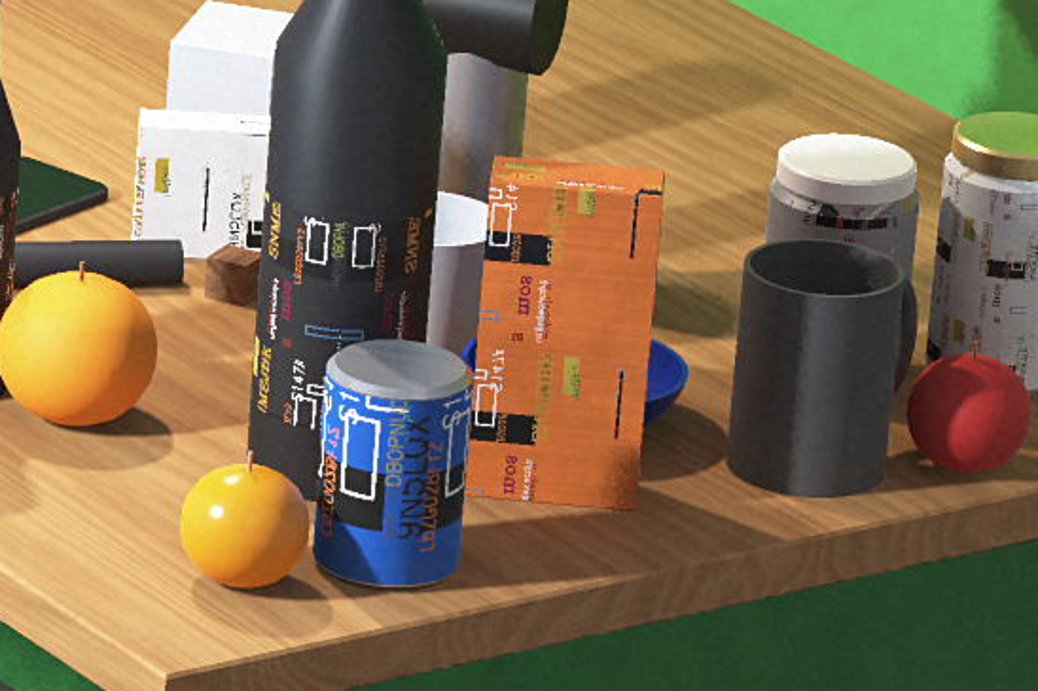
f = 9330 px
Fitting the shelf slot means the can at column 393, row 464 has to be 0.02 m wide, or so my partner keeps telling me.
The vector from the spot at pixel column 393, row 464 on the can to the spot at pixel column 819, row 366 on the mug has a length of 0.27 m.
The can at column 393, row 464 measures 0.07 m across.
